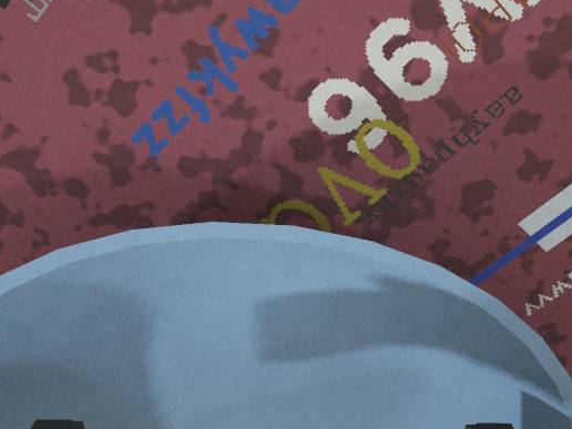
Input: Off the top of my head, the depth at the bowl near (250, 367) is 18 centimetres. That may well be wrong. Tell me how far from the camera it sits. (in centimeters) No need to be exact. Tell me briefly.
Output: Around 15 centimetres.
